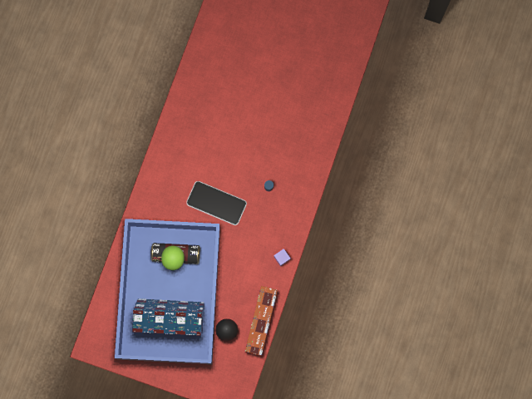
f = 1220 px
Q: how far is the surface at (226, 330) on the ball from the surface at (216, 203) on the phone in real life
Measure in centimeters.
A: 37 cm
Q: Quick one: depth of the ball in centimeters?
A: 332 cm
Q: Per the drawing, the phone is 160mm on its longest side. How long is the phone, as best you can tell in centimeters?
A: 16 cm
